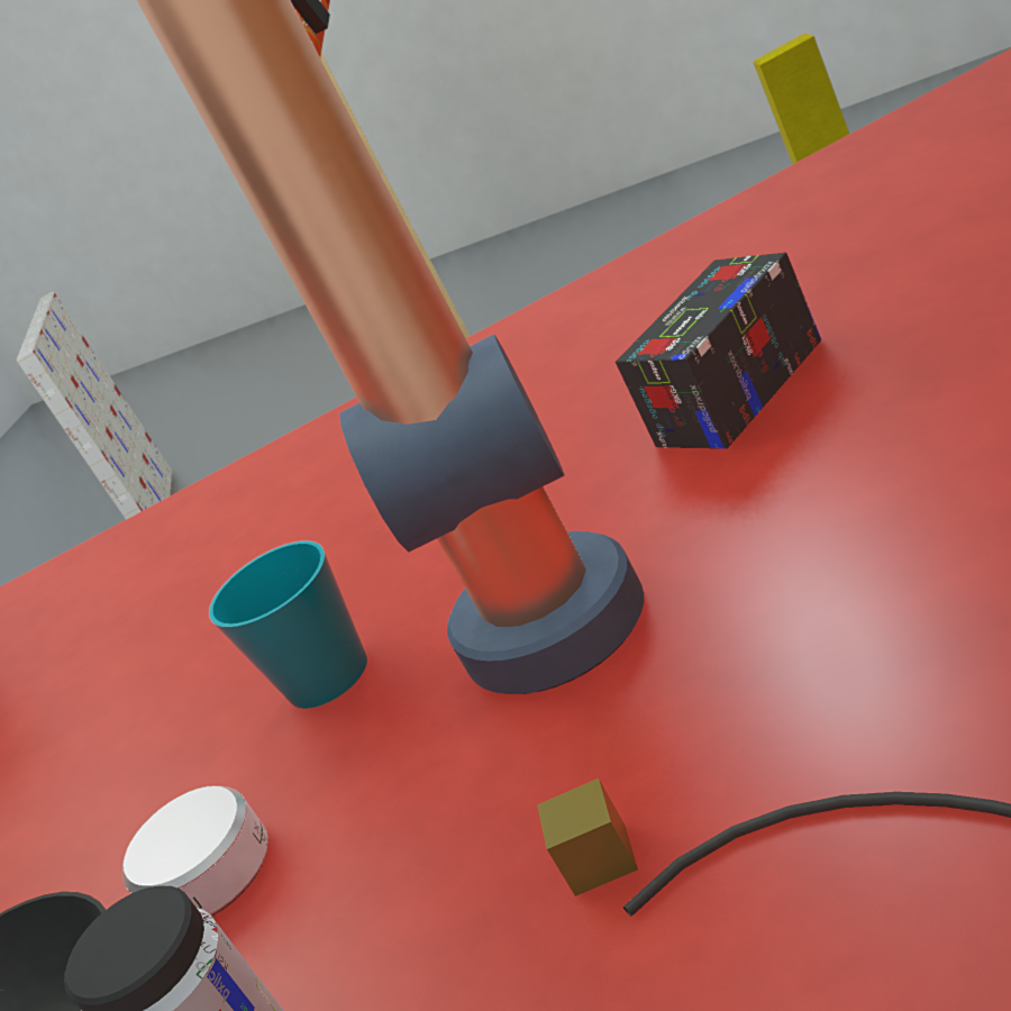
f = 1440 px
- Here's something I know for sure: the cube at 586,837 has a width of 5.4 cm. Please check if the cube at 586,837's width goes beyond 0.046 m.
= yes
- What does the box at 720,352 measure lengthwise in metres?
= 0.211
